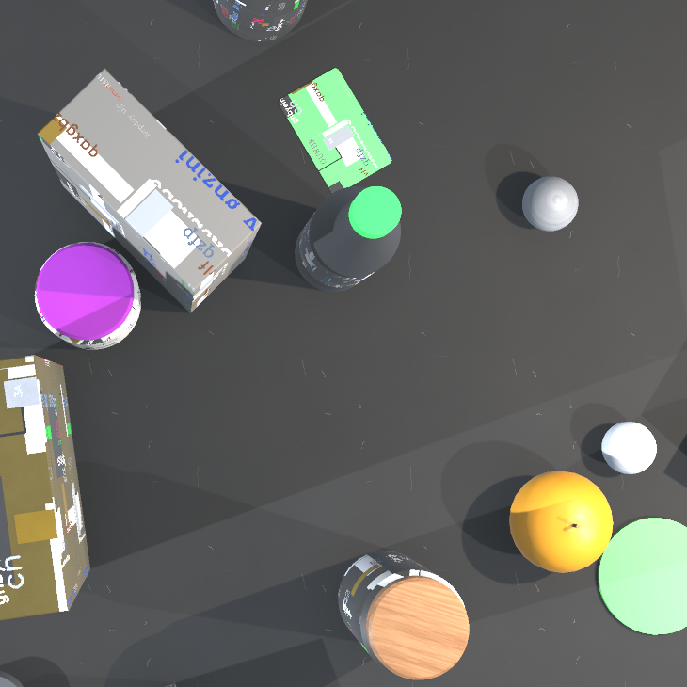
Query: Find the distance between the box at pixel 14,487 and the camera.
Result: Around 33.1 in.
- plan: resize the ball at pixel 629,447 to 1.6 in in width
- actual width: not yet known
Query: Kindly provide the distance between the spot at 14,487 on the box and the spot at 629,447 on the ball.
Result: Around 18.5 in.
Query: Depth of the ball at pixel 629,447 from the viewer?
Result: Around 40.7 in.
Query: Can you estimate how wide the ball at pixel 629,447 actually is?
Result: Around 1.5 in.
